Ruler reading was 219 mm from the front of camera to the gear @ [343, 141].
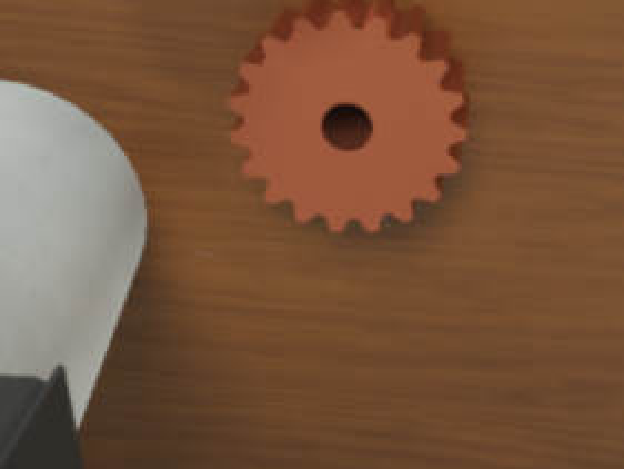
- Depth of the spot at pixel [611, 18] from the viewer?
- 212 mm.
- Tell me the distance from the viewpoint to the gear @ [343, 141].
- 219 mm.
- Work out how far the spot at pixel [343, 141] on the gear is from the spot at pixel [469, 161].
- 34 mm.
